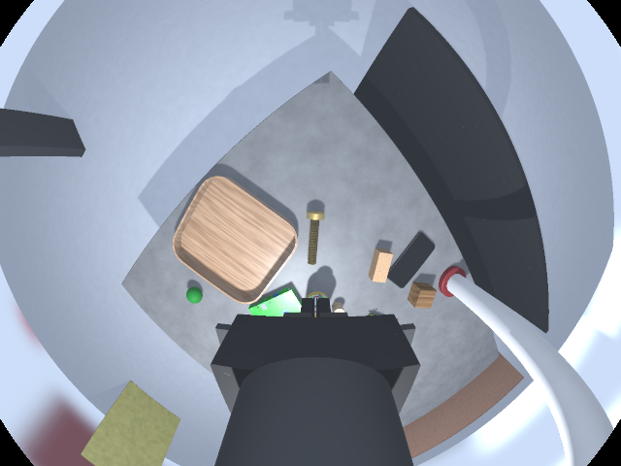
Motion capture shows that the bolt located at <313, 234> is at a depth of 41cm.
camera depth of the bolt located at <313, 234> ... 41cm
